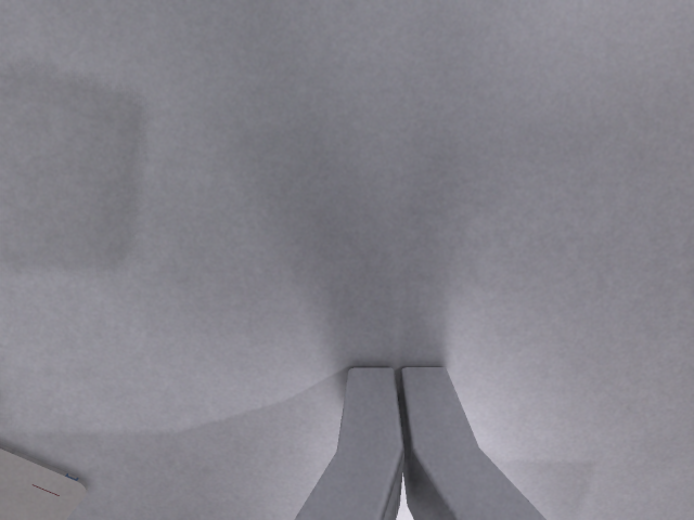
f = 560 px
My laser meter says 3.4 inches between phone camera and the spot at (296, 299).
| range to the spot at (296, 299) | 3.4 inches |
